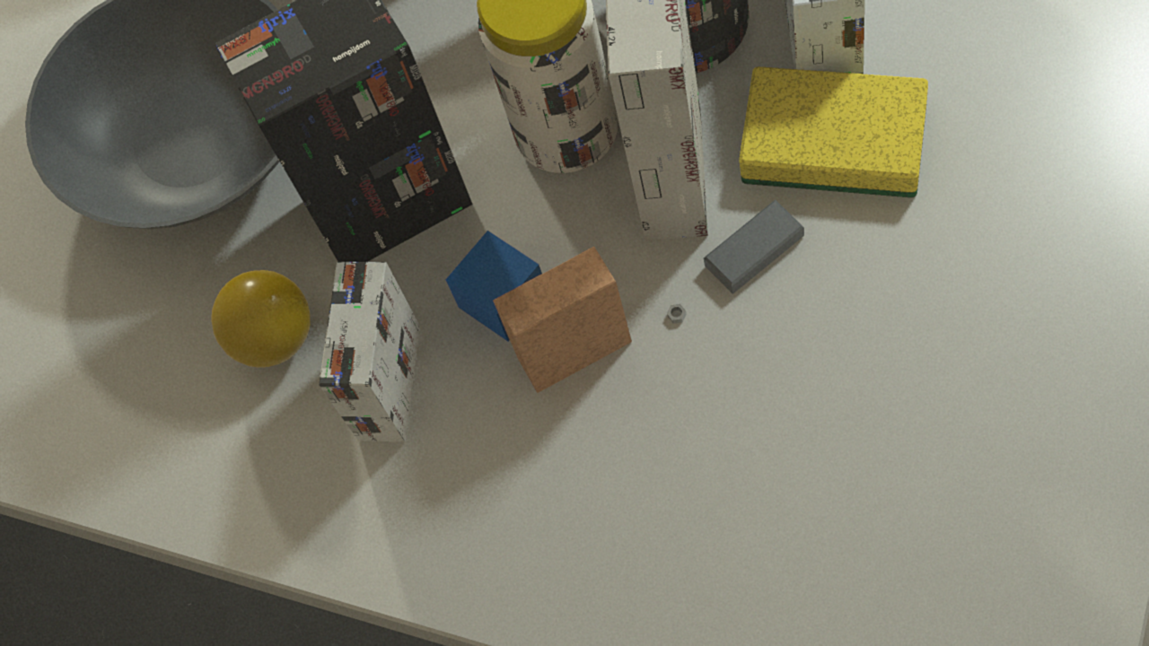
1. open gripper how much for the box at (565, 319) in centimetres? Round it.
6 cm
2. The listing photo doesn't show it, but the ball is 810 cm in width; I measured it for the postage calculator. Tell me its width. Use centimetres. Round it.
About 6 cm, going by the photo. Is 810 cm a typo?
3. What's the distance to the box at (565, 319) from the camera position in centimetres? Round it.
96 cm
